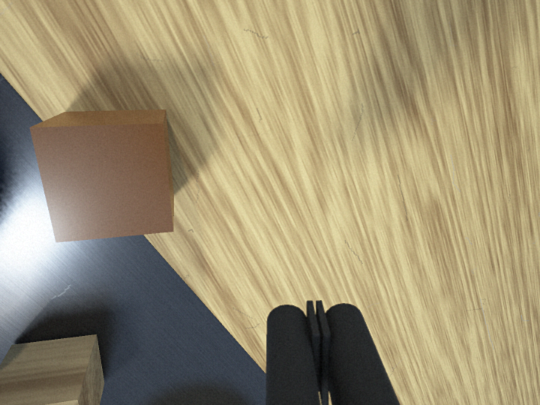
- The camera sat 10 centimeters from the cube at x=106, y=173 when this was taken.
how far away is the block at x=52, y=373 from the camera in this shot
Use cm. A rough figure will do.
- 13 centimeters.
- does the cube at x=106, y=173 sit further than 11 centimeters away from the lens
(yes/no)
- No.
